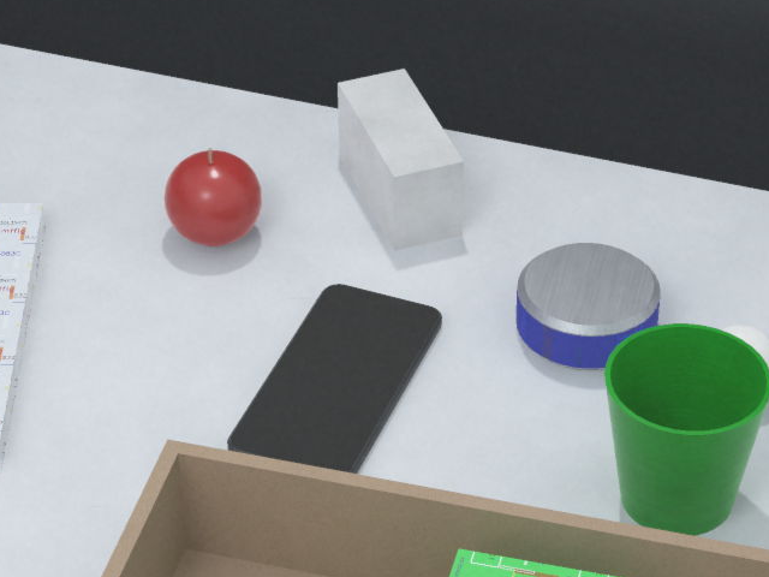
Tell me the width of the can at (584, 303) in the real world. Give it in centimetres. 8cm
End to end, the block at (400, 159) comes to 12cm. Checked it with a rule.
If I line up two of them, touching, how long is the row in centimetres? 24cm
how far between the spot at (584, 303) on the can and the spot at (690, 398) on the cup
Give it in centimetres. 11cm
